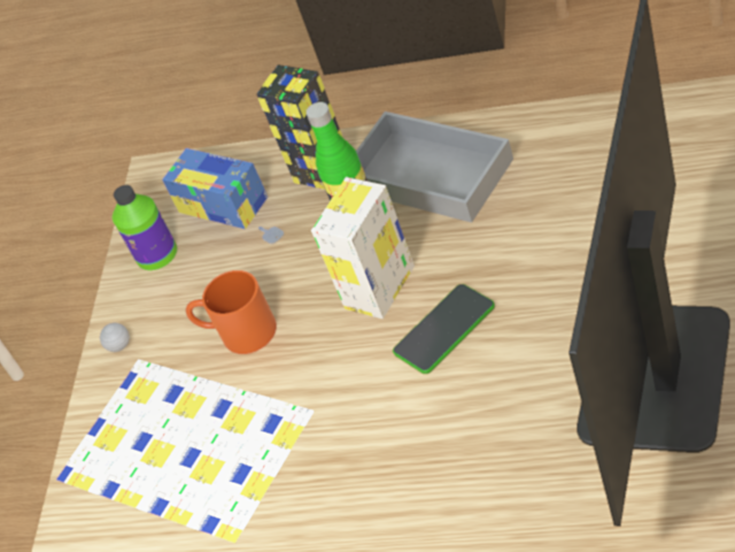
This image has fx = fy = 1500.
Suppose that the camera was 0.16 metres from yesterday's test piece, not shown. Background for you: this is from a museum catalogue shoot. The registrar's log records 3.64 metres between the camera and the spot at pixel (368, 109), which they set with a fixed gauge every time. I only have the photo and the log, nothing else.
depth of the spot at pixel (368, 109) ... 3.64 metres
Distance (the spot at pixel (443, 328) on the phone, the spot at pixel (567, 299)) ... 0.17 metres
